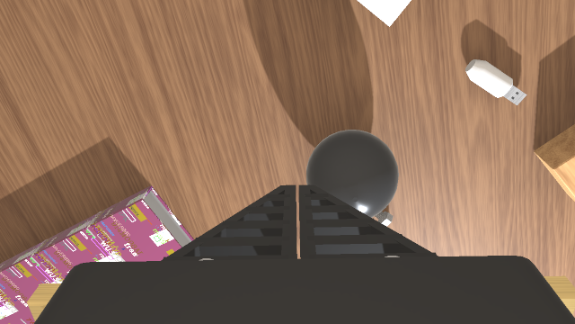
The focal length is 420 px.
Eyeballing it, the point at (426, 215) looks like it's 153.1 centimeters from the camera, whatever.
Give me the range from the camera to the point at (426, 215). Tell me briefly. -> Roughly 30.4 centimeters from the viewpoint.
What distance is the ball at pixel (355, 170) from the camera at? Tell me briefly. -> Estimated at 23.3 centimeters.
